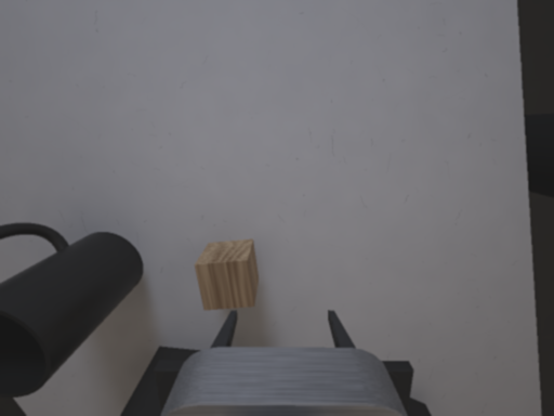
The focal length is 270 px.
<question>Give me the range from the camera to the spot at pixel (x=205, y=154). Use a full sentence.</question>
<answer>The distance from the camera to the spot at pixel (x=205, y=154) is 234 mm.</answer>
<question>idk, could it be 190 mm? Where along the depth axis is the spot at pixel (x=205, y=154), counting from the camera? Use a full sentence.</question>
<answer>Seen from the camera, the spot at pixel (x=205, y=154) lies at a depth of 234 mm.</answer>
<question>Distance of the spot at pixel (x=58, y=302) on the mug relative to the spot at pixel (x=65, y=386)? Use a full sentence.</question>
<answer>The straight-line distance between the spot at pixel (x=58, y=302) on the mug and the spot at pixel (x=65, y=386) is 230 mm.</answer>
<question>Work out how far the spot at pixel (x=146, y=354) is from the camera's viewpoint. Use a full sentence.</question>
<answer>The spot at pixel (x=146, y=354) has a depth from the camera of 299 mm.</answer>
